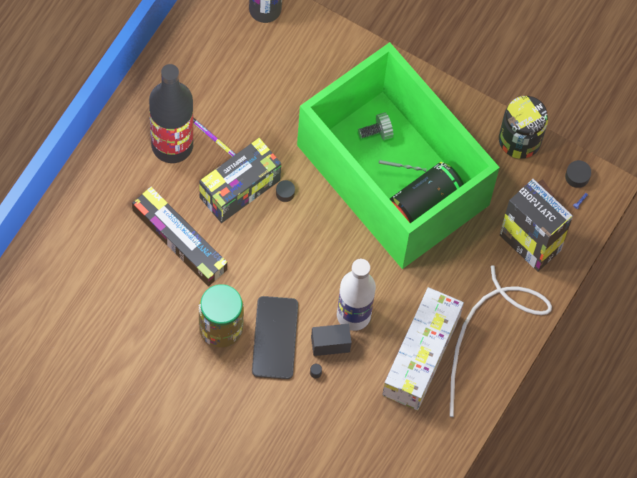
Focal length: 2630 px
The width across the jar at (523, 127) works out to 0.08 meters.
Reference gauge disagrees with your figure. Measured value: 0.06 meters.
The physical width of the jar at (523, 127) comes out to 0.06 meters.
